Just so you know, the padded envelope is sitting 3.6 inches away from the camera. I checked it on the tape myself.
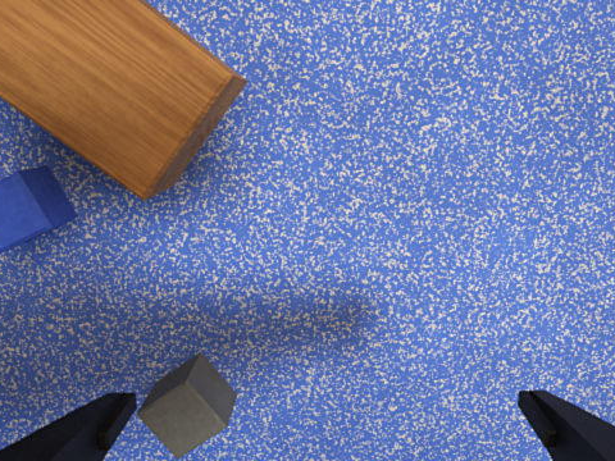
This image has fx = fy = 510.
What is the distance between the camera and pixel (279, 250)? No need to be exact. The range from the camera to pixel (279, 250) is 8 inches.
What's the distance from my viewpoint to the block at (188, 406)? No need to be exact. The block at (188, 406) is at a depth of 7 inches.
